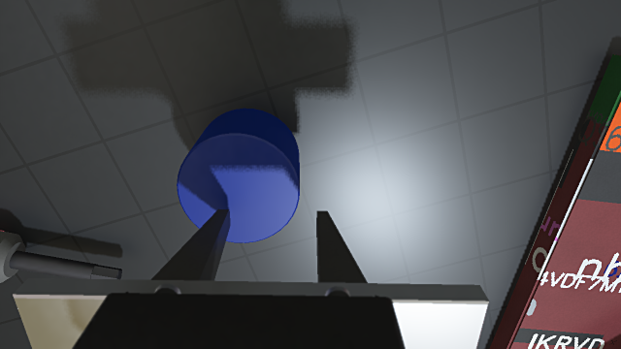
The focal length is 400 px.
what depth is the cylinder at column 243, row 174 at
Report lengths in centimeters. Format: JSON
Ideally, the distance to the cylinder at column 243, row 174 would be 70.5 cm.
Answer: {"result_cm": 12.9}
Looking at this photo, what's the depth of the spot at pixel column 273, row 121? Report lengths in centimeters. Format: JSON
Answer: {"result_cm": 14.6}
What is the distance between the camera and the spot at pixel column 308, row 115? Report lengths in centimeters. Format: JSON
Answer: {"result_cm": 15.4}
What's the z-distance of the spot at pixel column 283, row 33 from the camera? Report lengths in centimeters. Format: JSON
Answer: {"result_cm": 14.1}
